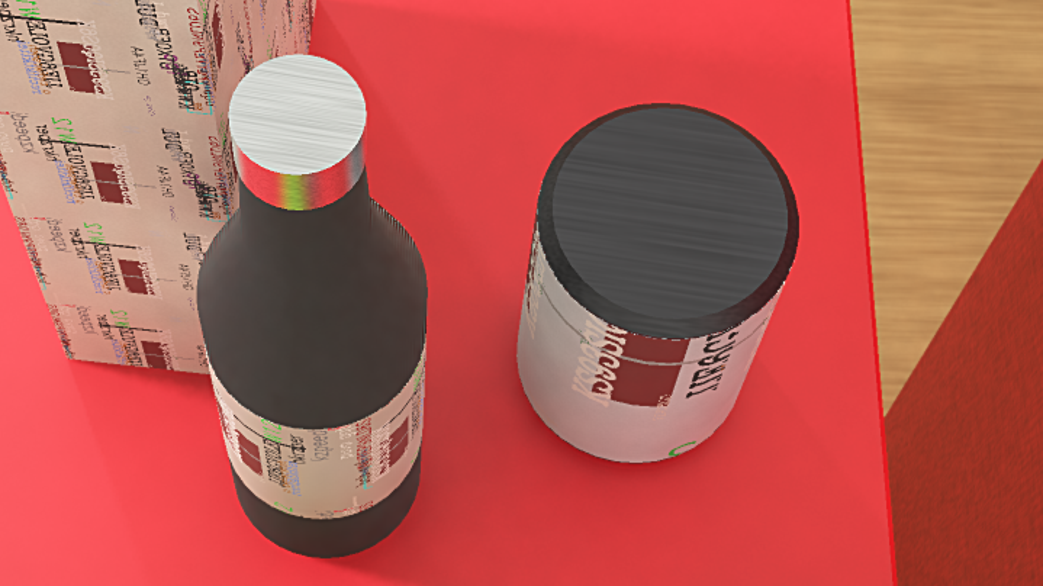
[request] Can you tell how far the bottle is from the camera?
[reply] 50.3 cm
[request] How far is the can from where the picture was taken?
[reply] 56.9 cm
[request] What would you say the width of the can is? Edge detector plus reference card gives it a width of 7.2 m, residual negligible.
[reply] It looks closer to 7.2 cm, so I'd double-check that 7.2 m.
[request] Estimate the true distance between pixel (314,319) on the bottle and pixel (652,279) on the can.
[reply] 11.2 cm
